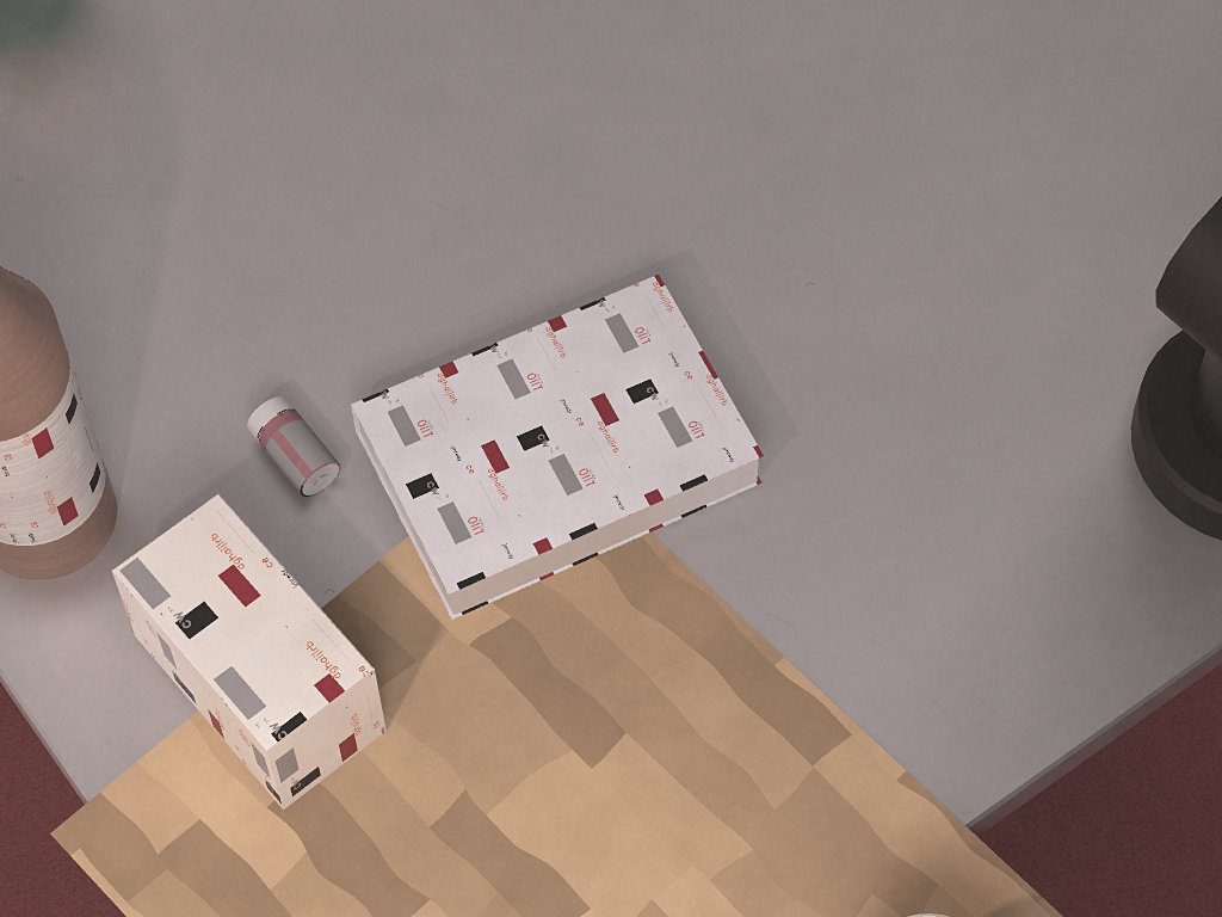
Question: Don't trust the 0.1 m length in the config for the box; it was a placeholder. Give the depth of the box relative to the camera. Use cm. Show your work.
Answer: Real size: about 14.7 cm
Endpoints: (156, 537), (347, 760)
Size in the image = sqrt((347 - 156)^2 + (760 - 537)^2) = 294 px
Focal length: about 3070 px
Depth = focal length * real size / size in the image = 3070 * 14.7 / 294 = 153.5 cm
